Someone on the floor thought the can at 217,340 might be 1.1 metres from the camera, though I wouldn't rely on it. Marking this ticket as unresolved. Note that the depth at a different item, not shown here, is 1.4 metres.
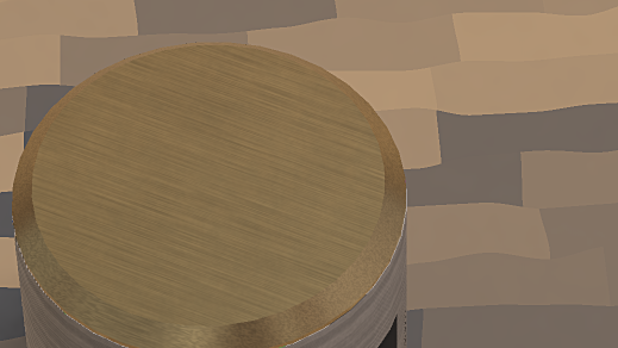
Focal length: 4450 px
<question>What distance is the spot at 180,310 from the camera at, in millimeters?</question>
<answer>811</answer>
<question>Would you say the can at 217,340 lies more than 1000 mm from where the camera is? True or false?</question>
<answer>False.</answer>
